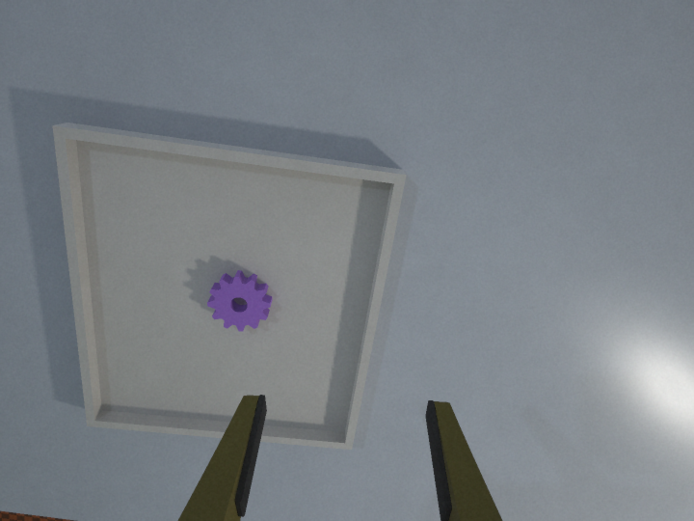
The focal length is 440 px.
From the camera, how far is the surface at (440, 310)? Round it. 24 cm
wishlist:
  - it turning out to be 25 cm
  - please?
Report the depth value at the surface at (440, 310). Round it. 24 cm
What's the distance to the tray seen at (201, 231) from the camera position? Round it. 22 cm
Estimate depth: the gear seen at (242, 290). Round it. 22 cm
